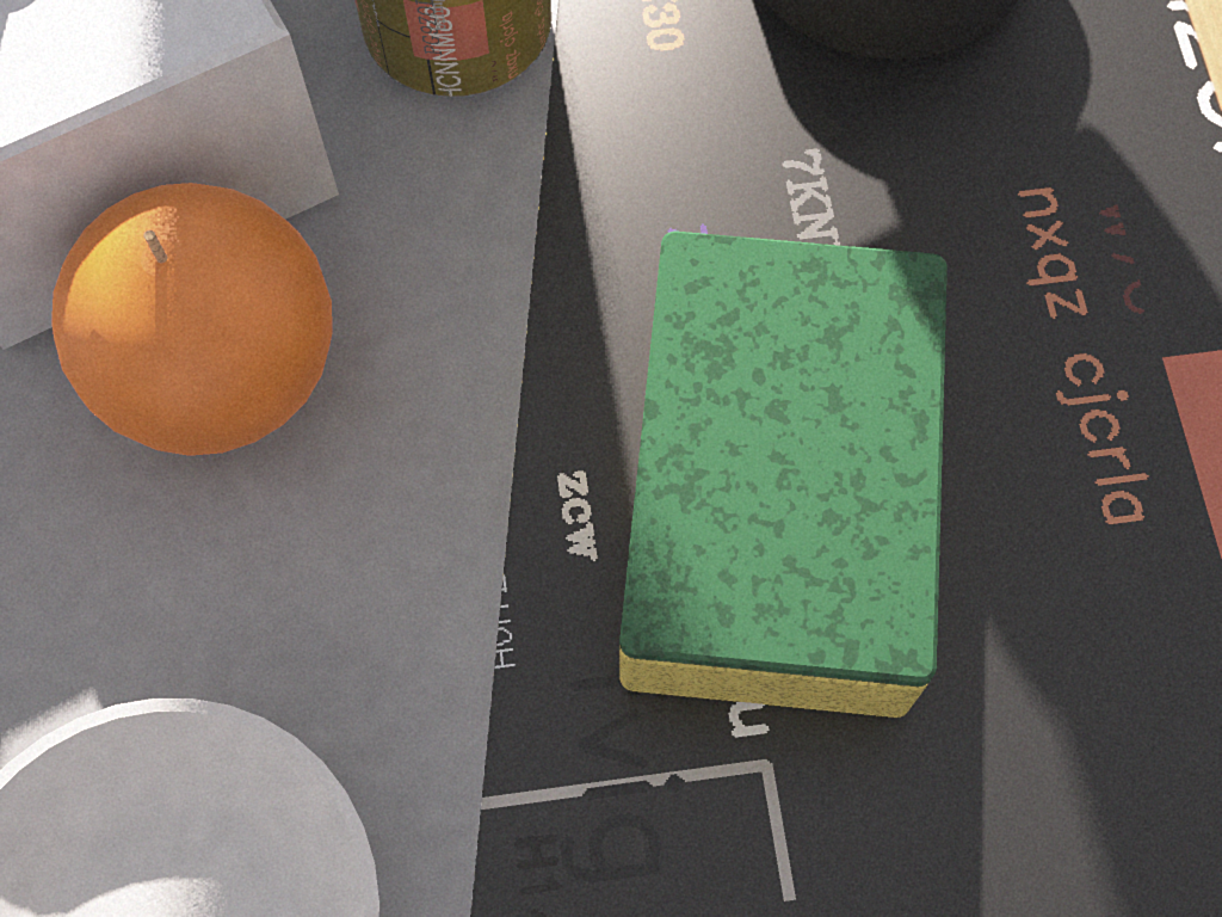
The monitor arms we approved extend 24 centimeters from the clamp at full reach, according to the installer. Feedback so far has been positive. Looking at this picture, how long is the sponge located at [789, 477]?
~11 centimeters.

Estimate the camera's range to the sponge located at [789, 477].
~35.6 centimeters.

